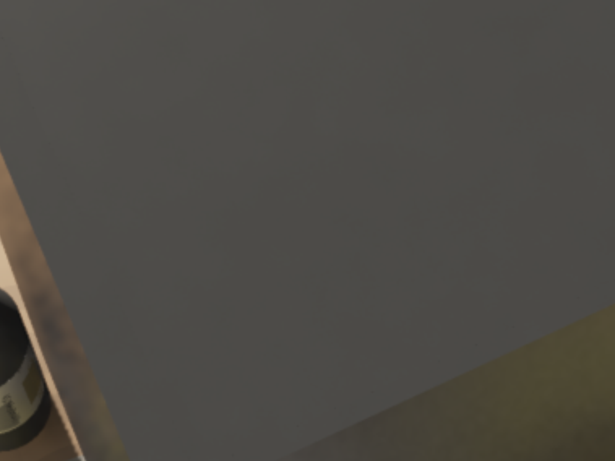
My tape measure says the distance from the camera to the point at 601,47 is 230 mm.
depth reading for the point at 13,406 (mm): 634
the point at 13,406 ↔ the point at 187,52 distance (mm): 452
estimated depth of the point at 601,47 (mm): 230
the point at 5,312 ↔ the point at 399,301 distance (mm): 411
